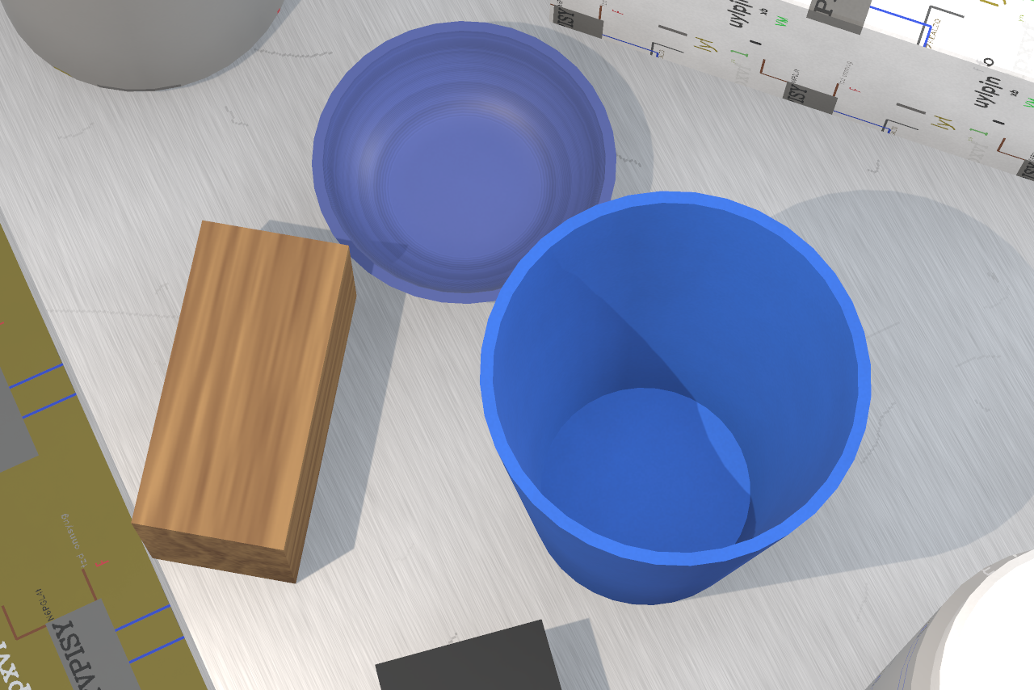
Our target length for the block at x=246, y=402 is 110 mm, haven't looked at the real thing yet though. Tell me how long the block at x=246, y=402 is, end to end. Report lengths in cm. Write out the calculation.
Distance: about 62.8 cm
Edge pixels: (210, 568), (280, 234)
Span in pixels = sqrt((280 - 210)^2 + (568 - 234)^2) = 341 px
Focal length: about 2360 px
Actual span = distance * span in pixels / focal length = 62.8 * 341 / 2360 = 9.1 cm
